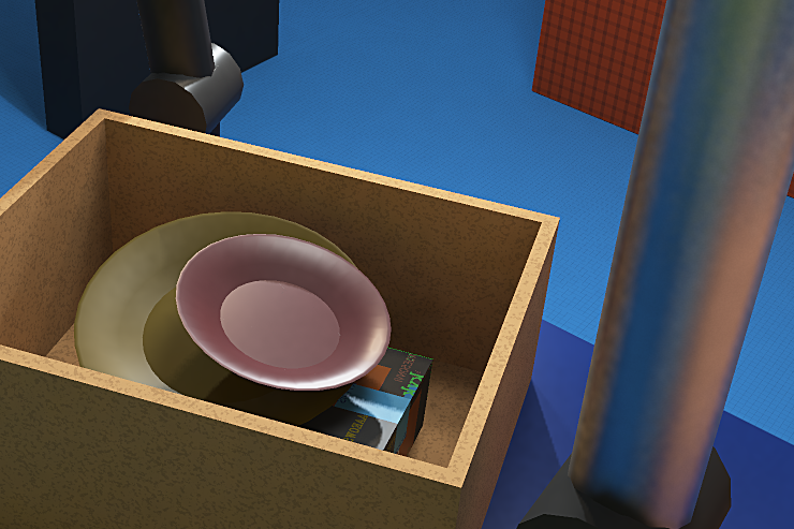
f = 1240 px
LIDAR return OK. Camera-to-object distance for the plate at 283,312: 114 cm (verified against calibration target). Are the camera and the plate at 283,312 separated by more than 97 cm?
yep

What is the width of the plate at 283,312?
about 20 cm

